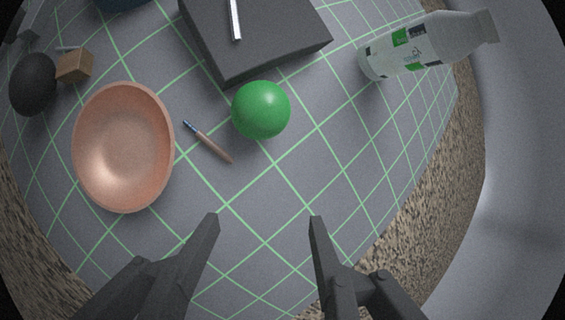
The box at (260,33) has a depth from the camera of 11.5 centimetres.
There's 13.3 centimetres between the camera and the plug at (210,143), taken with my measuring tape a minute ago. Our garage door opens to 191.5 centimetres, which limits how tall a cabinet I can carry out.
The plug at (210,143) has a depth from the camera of 13.3 centimetres.
